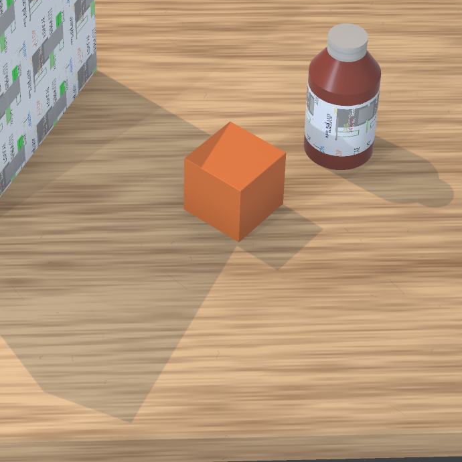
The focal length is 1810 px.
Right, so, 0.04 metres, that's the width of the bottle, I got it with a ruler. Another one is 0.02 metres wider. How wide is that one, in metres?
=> It works out to 0.06 metres.
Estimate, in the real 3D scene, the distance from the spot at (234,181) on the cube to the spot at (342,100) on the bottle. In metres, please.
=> I get 0.08 metres.
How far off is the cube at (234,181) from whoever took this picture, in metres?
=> The depth is 0.96 metres.
